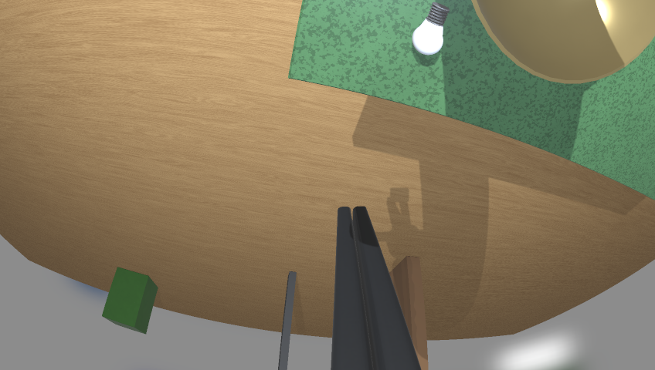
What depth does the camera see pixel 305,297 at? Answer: roughly 2.556 m
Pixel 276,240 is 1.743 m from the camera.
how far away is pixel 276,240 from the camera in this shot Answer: 1.743 m
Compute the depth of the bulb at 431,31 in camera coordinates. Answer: roughly 0.186 m
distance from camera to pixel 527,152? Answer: roughly 1.09 m
